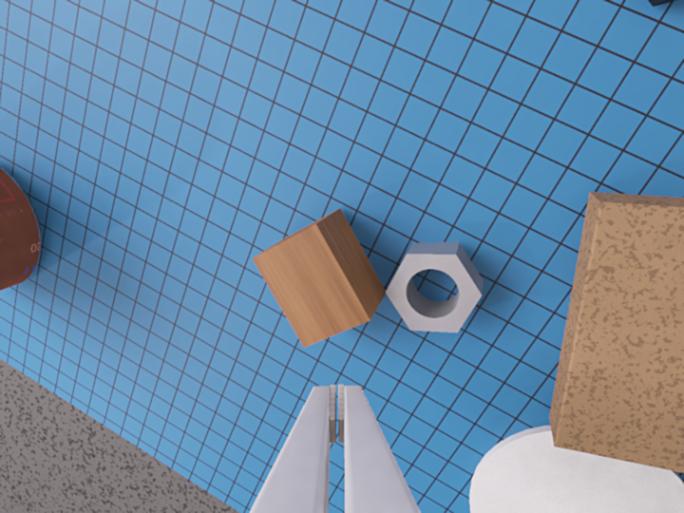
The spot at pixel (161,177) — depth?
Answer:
roughly 0.225 m
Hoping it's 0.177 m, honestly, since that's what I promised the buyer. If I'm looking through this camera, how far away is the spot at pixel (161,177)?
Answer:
roughly 0.225 m
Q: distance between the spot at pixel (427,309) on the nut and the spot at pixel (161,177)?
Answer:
roughly 0.139 m
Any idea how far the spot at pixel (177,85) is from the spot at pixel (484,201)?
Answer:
roughly 0.141 m
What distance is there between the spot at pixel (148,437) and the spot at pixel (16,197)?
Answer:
roughly 0.154 m
